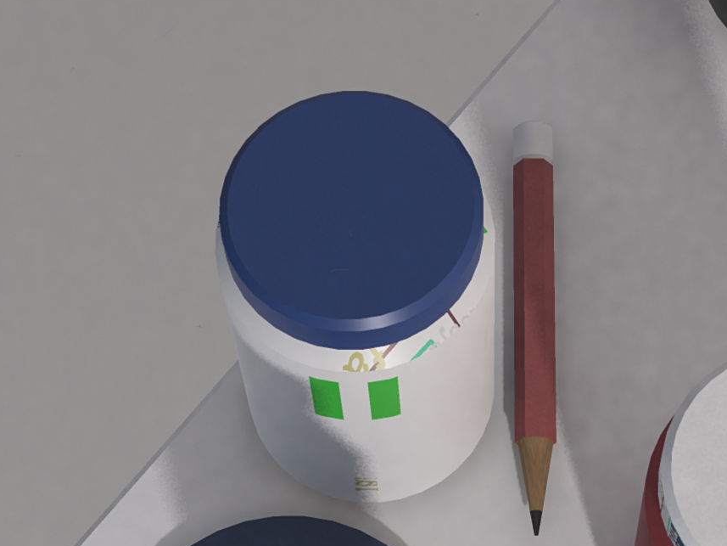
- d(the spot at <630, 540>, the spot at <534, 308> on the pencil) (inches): 2.6
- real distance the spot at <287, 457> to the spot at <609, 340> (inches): 3.7
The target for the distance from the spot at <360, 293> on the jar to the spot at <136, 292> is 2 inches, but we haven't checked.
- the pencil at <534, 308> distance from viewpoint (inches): 27.2
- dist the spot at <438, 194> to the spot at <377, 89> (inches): 44.9
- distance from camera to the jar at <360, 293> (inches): 22.8
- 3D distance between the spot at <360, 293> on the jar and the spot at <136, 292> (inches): 43.4
